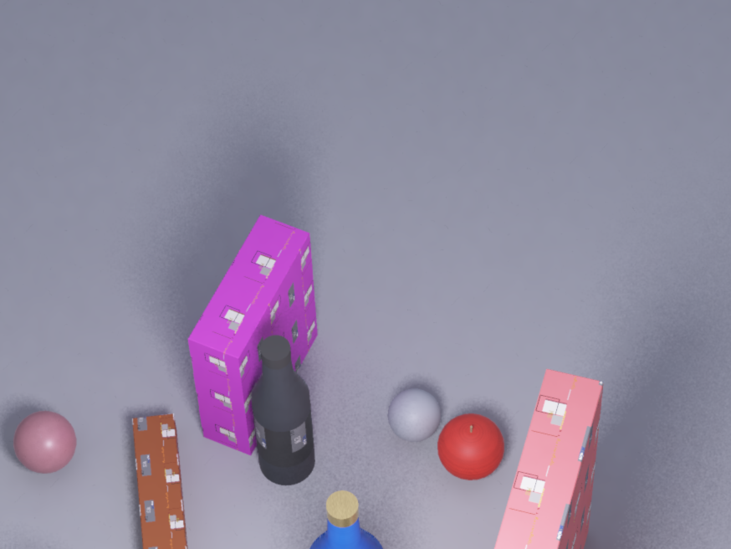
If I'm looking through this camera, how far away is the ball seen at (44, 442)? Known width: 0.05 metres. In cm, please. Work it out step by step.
Physical size = 5.0 cm (as stated)
Edges: (13, 442), (75, 442)
Apparent size = 75 - 13 = 62 px
Focal length ≈ 2580 px
Distance = focal length * physical size / apparent size = 2580 * 5.0 / 62 = 208.1 cm
